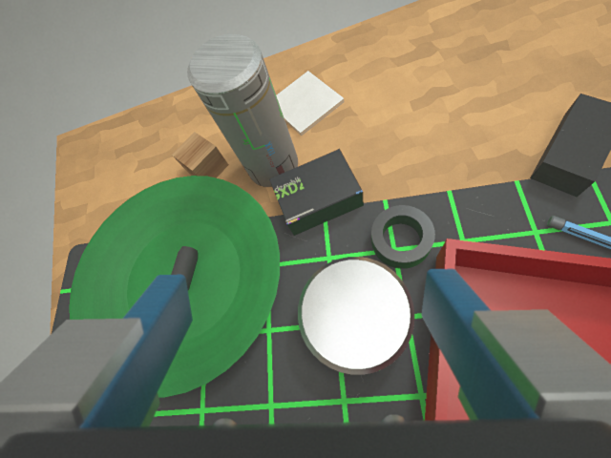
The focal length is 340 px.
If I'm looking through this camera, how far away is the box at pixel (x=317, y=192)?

29.4 cm

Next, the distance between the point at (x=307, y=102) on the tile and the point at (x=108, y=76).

148.5 cm

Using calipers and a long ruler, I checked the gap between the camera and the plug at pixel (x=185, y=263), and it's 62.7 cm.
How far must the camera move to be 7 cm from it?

55.7 cm

